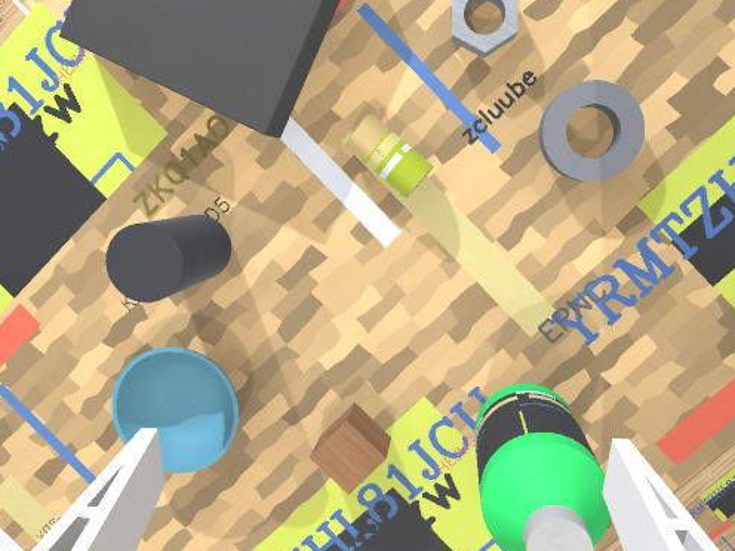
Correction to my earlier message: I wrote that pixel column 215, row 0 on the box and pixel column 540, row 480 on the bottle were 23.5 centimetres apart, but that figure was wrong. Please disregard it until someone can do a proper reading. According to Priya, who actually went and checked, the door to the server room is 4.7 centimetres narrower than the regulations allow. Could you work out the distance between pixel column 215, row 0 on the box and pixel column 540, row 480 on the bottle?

Roughly 31.9 centimetres.

